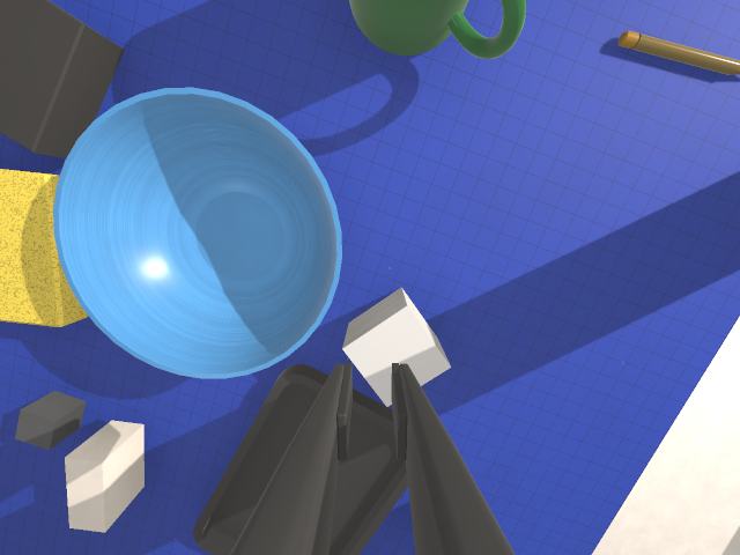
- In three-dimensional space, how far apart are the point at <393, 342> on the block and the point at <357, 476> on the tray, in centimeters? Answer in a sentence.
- As the crow flies, the point at <393, 342> on the block to the point at <357, 476> on the tray is 15.1 cm.
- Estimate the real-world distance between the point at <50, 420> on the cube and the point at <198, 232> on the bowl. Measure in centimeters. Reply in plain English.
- Straight-line distance, the point at <50, 420> on the cube to the point at <198, 232> on the bowl: 18.2 cm.
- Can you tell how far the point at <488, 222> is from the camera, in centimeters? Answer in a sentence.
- Relative to the camera, the point at <488, 222> sits at a depth of 23.9 cm.
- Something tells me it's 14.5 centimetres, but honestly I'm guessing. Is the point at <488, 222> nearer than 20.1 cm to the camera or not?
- No
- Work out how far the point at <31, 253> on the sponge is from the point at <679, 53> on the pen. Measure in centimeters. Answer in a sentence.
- The distance from the point at <31, 253> on the sponge to the point at <679, 53> on the pen is 43.9 cm.
